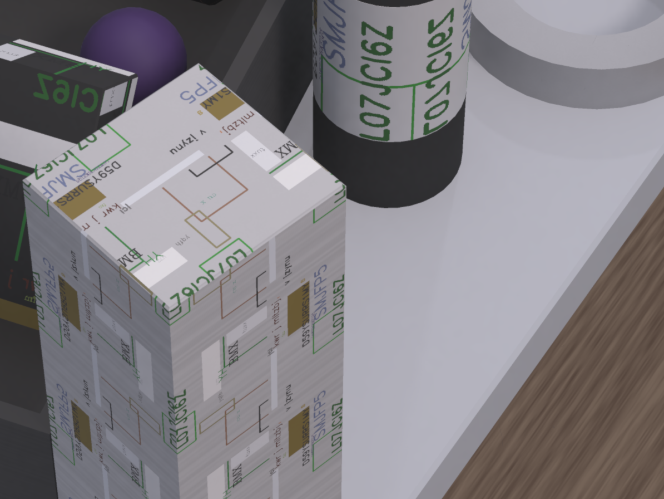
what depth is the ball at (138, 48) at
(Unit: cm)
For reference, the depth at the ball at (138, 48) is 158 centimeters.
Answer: 158 centimetres
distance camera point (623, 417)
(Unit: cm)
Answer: 263.8 centimetres
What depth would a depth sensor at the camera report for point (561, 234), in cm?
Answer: 157.7 centimetres
